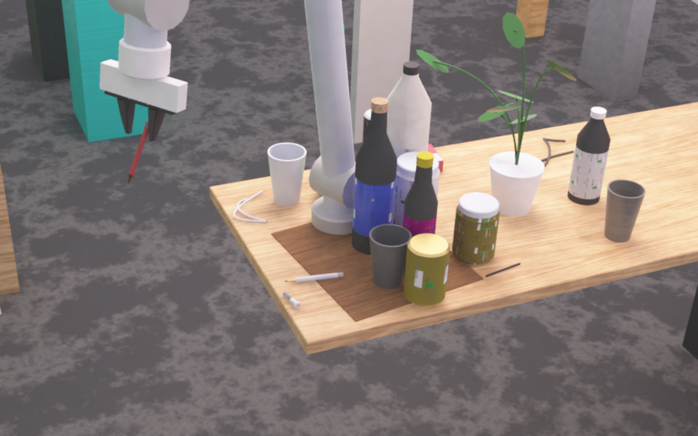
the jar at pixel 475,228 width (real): 0.08 meters
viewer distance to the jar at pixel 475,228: 1.94 meters
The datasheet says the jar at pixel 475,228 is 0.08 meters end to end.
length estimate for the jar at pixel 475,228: 0.08 meters
